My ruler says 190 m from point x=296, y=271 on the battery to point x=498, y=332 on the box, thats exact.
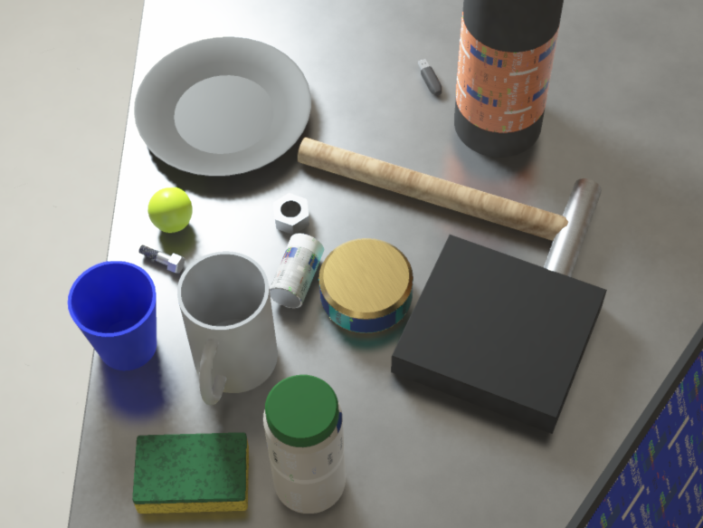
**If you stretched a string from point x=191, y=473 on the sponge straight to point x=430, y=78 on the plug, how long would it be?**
about 483 mm

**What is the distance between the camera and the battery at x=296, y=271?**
about 1186 mm

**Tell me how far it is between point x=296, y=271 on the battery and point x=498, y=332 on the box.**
I think there's been a mix-up: it looks like 190 mm, not 190 m.

